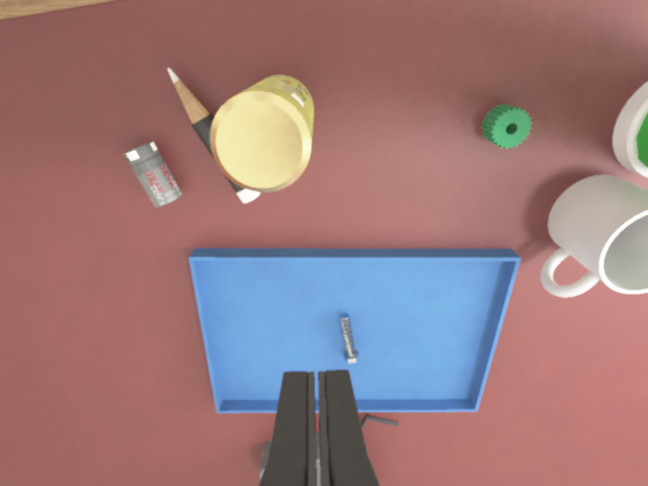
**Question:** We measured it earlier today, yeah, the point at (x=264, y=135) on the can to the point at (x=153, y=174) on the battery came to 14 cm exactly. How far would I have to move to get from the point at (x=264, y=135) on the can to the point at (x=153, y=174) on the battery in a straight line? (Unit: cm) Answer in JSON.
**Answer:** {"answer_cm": 14}

